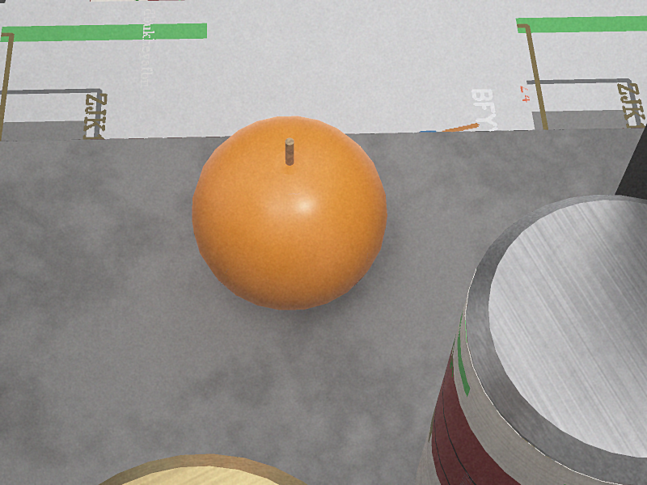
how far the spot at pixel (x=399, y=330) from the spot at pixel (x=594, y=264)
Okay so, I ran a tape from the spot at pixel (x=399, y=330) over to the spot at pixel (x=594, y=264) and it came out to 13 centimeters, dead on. 13 centimeters.
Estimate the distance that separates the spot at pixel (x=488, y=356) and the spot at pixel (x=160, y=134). Approx. 20 centimeters.
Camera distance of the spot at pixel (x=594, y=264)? Approx. 23 centimeters.
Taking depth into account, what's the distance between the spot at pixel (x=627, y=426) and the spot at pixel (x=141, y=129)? Approx. 23 centimeters.
